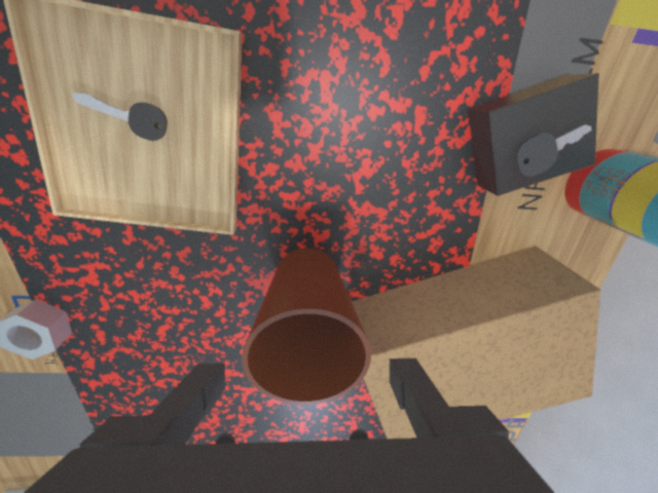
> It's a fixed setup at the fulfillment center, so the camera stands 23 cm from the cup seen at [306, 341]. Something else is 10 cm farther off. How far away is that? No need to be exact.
33 cm
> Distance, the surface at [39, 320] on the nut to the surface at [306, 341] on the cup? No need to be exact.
approximately 21 cm
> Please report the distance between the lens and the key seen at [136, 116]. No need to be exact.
approximately 19 cm
